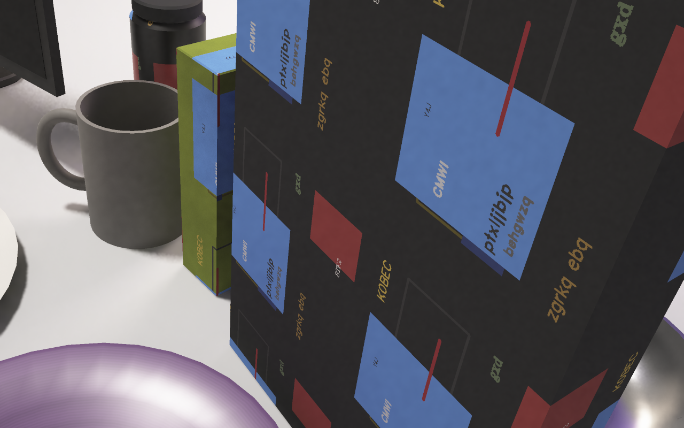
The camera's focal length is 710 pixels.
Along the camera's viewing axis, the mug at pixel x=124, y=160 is 46.9 centimetres out.
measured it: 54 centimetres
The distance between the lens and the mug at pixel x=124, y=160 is 54 centimetres.
